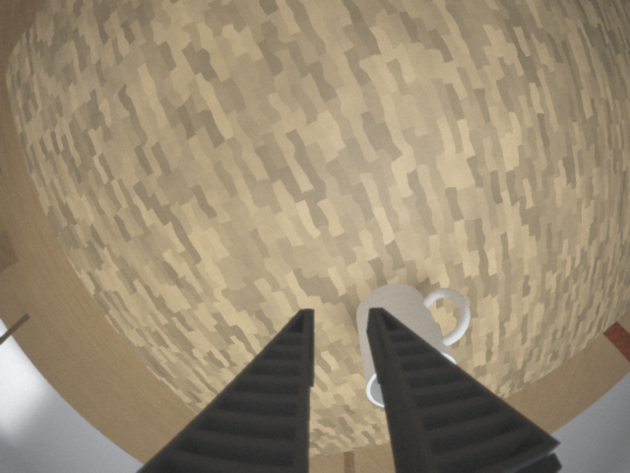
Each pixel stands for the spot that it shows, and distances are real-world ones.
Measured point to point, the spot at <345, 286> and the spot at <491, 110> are 0.24m apart.
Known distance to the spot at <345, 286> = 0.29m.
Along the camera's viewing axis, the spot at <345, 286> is 0.29m out.
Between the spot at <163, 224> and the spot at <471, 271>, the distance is 0.36m.
